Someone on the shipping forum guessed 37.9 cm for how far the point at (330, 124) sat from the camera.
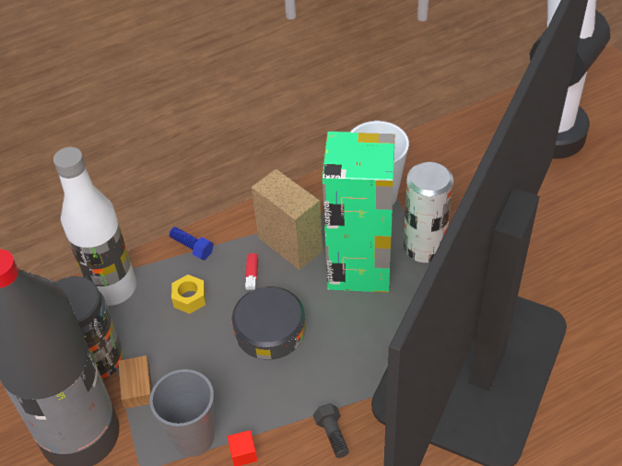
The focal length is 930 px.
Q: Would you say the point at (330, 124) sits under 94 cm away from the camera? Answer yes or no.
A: No
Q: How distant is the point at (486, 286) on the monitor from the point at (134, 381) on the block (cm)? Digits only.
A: 41.3
